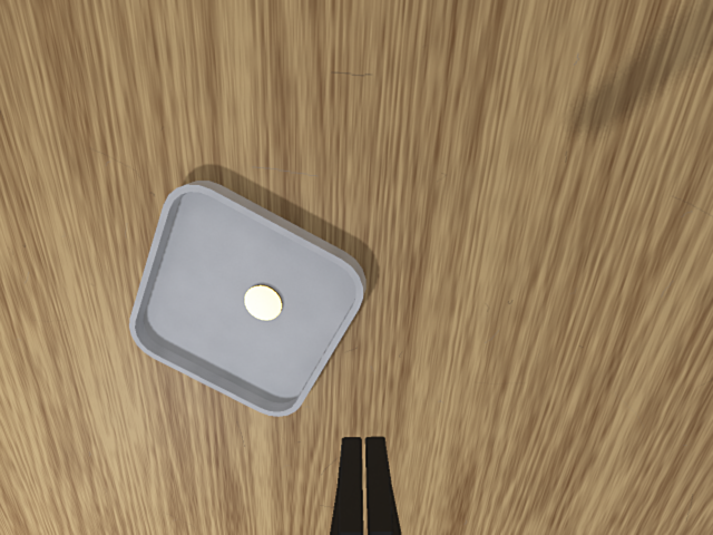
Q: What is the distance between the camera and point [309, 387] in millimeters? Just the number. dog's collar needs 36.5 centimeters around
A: 274
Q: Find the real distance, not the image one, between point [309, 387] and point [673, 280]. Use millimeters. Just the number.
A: 222
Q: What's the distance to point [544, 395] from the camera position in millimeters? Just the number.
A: 263
